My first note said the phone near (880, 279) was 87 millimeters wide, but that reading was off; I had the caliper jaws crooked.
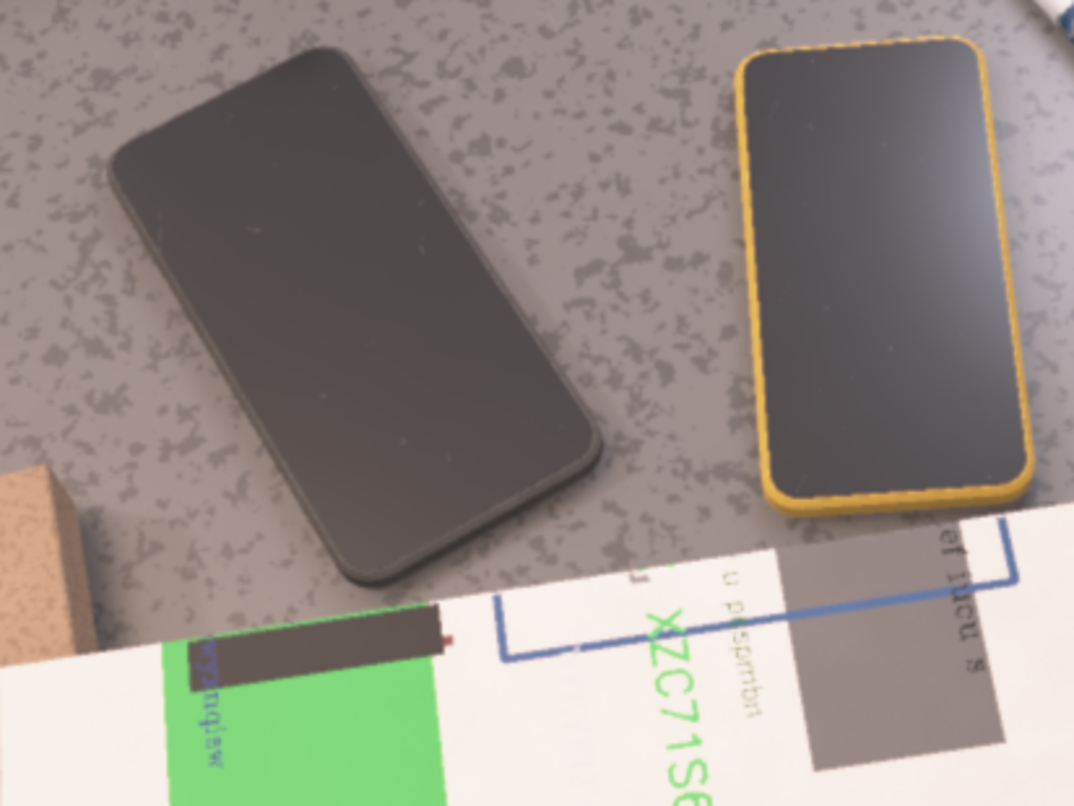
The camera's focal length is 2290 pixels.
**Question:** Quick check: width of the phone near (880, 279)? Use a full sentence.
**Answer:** Edge to edge, the phone near (880, 279) spans 69 millimeters.

